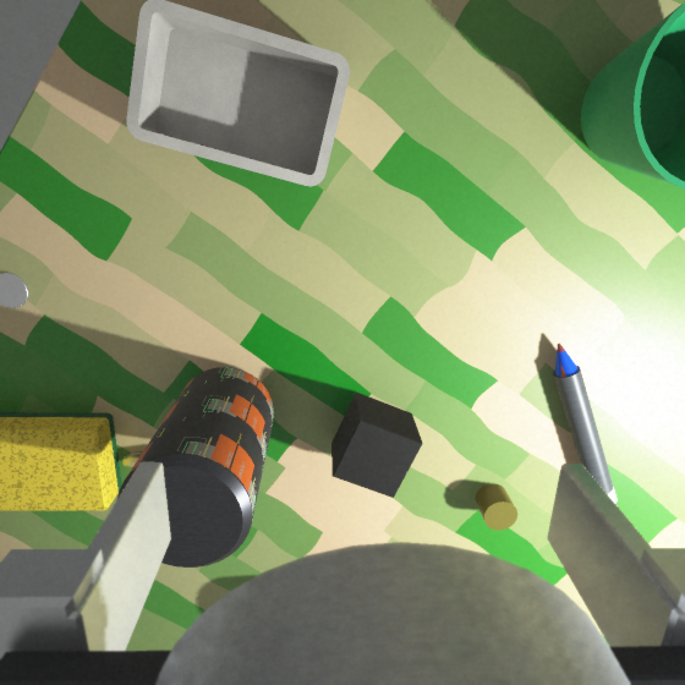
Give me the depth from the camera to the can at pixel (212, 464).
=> The depth is 24.2 centimeters.
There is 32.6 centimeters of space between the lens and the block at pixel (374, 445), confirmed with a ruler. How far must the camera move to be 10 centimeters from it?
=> Going by the figure you gave, it's 22.6 centimeters.
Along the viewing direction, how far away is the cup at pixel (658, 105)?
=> The depth is 30.5 centimeters.
